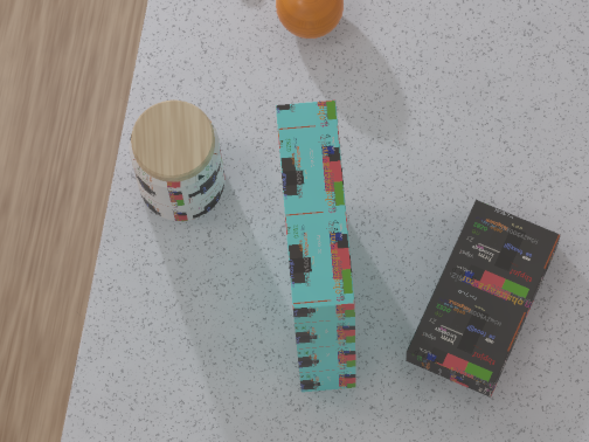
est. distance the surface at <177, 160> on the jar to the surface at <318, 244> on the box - 0.8 ft
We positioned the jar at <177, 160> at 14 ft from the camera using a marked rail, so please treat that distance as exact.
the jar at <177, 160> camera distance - 14 ft
